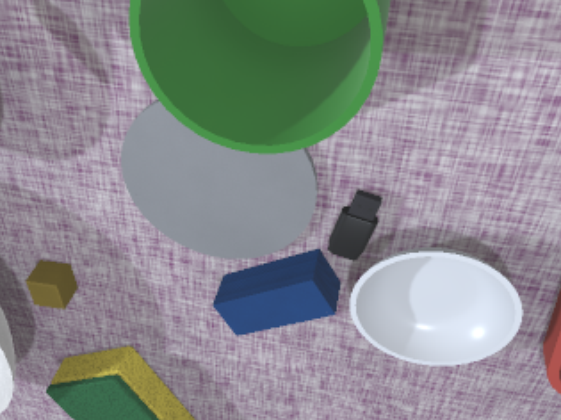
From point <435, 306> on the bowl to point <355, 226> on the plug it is 66 millimetres.
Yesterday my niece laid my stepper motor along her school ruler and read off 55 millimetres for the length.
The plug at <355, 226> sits 289 millimetres from the camera.
